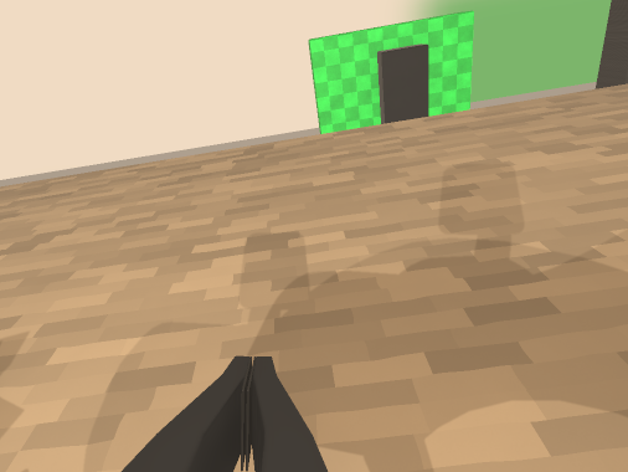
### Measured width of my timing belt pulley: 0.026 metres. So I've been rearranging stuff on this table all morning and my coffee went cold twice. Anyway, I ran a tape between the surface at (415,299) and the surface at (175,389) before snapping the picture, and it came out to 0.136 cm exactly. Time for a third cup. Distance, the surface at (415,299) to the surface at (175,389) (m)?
I think there's been a mix-up: it looks like 0.136 metres, not 0.136 cm.

